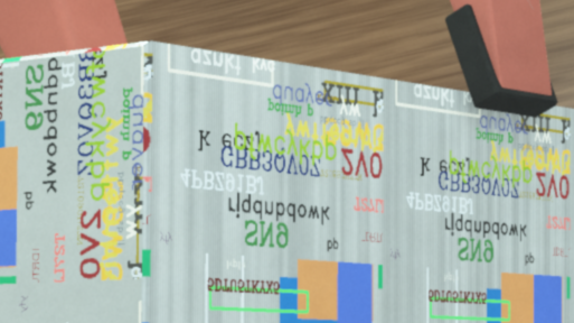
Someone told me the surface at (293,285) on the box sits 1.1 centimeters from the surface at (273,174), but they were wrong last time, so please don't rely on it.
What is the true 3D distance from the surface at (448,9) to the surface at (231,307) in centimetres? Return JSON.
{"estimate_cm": 44.2}

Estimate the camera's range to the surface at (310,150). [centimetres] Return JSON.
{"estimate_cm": 42.6}

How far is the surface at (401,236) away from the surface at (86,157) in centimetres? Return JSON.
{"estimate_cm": 6.8}

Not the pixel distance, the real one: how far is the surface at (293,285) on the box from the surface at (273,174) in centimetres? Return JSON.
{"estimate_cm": 2}

